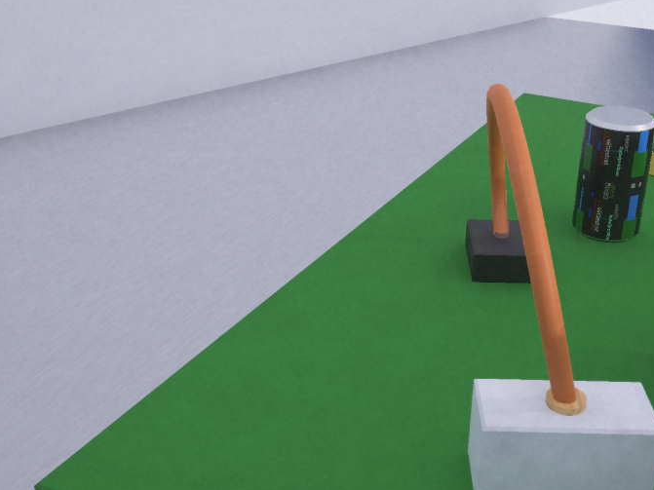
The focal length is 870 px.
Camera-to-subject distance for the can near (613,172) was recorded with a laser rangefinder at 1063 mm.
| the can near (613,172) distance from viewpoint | 1063 mm |
